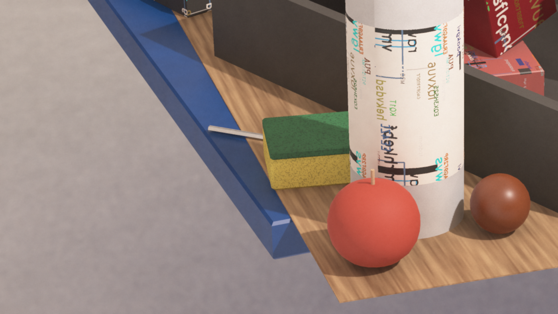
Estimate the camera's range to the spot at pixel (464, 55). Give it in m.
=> Measured from the camera, the spot at pixel (464, 55) is 1.61 m away.
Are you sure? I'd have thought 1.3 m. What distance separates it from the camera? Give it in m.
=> The distance from the camera to the spot at pixel (464, 55) is 1.61 m.
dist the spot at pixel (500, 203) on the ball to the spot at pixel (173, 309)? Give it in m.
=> Measured point to point, the spot at pixel (500, 203) on the ball and the spot at pixel (173, 309) are 1.25 m apart.
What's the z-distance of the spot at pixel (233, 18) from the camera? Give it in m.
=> The distance between the lens and the spot at pixel (233, 18) is 1.66 m.
